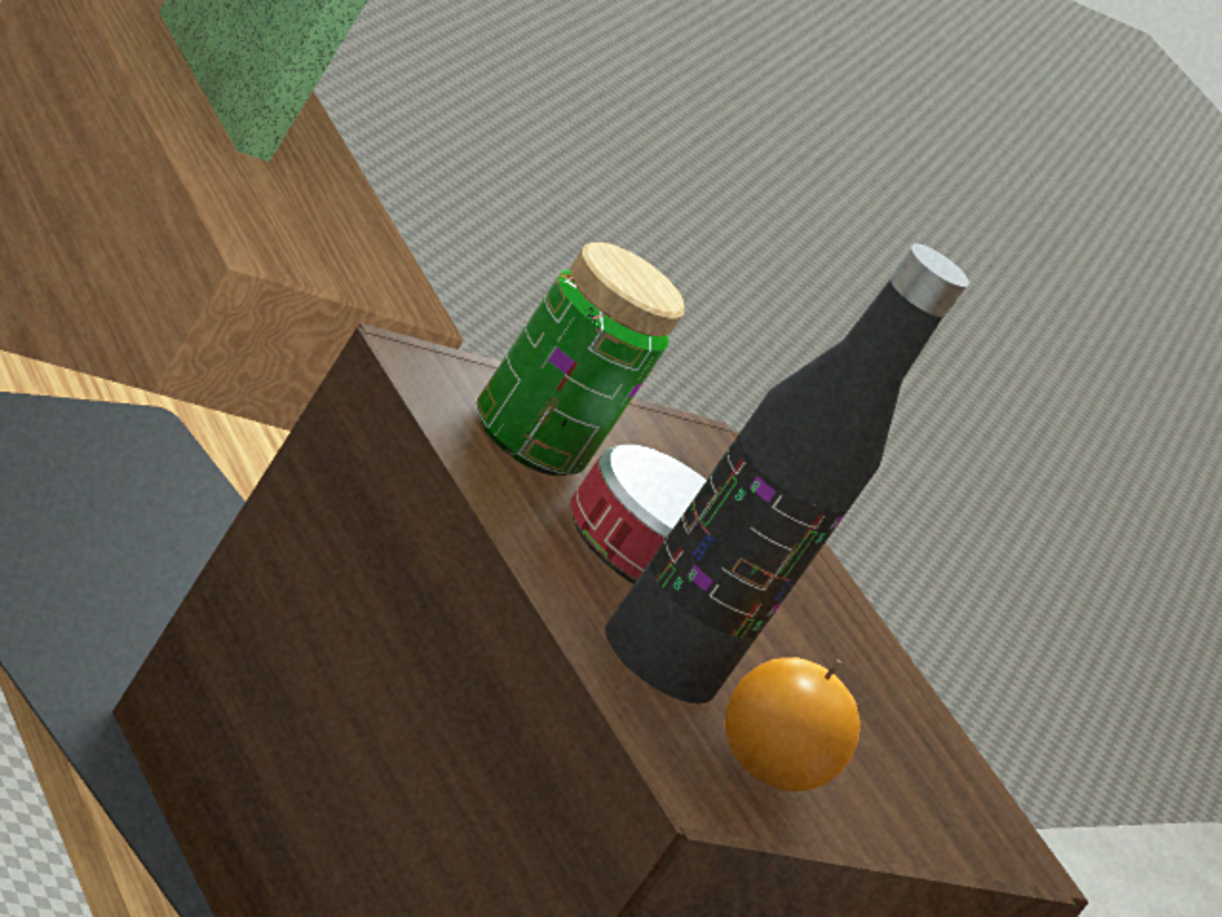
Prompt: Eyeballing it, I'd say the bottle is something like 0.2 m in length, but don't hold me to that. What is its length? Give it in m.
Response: I'd put the bottle at 0.24 m.

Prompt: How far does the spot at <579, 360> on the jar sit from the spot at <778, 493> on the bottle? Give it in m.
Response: Around 0.17 m, point to point.

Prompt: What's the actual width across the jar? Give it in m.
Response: Just about 0.06 m.

